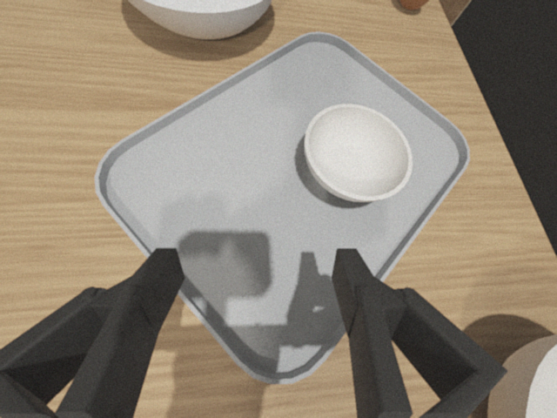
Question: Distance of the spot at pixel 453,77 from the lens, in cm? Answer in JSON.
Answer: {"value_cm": 25.8}

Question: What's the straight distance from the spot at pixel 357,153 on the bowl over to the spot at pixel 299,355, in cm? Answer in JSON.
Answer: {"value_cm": 16.3}

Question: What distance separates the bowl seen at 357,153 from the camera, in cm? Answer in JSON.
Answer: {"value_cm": 19.5}

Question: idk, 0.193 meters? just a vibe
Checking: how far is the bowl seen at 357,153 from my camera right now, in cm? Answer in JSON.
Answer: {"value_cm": 19.5}

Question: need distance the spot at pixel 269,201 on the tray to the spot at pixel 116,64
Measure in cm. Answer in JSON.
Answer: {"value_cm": 19.3}

